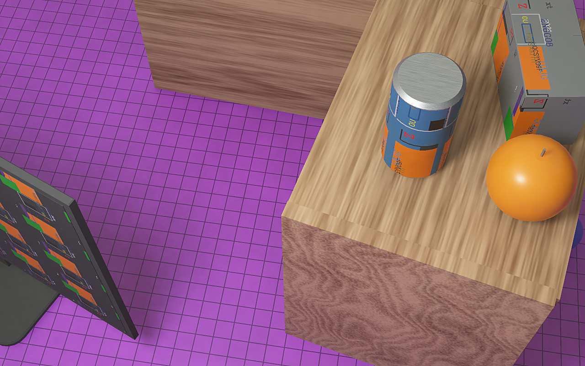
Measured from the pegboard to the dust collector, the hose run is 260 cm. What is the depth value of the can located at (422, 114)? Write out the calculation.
True size ≈ 6.3 cm
Edge pixels: (387, 109), (456, 121)
Apparent size = √((456 - 387)² + (121 - 109)²) = 70 px
Focal length ≈ 800 px
Distance = focal length × true size / apparent size = 800 × 6.3 / 70 = 72.0 cm
